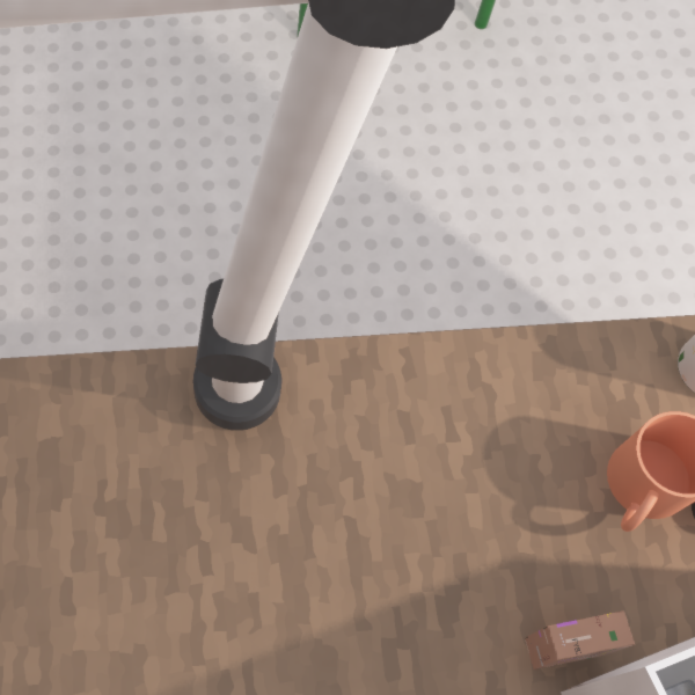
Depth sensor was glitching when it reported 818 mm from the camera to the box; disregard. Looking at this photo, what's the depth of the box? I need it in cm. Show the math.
Actual size ≈ 9.6 cm
Edge pixels: (528, 650), (629, 629)
Size in the image = √((629 - 528)² + (650 - 629)²) = 103 px
Focal length ≈ 1060 px
Depth = focal length × actual size / size in the image = 1060 × 9.6 / 103 = 98.8 cm
